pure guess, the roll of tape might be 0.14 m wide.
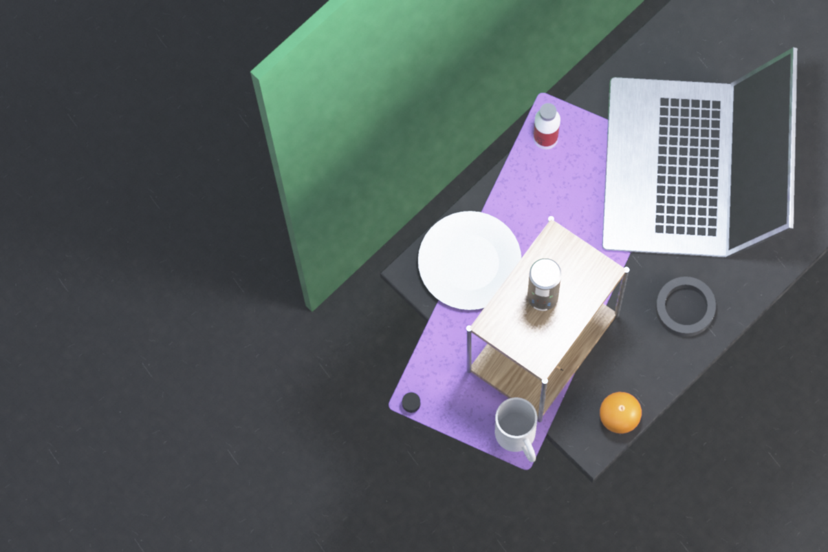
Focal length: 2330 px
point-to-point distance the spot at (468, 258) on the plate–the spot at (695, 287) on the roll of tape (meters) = 0.41
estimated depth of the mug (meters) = 4.13
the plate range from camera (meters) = 4.23
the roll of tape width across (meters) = 0.1
